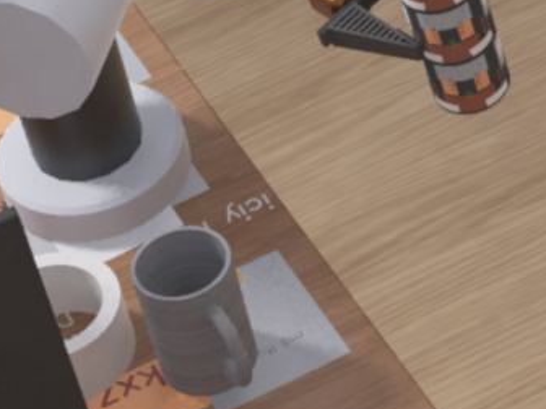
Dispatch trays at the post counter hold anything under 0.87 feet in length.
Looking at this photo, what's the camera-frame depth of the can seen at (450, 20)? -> 5.5 feet
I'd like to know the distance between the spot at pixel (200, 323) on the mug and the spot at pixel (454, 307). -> 4 feet
